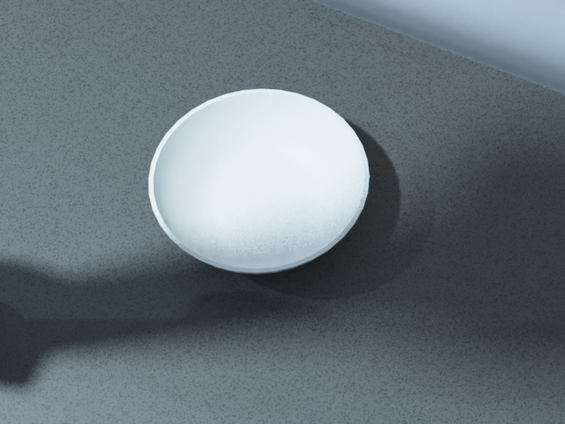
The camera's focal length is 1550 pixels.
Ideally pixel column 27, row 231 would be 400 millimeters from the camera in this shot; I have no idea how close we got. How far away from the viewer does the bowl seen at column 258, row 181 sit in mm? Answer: 1054
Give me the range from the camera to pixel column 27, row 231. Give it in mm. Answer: 1045
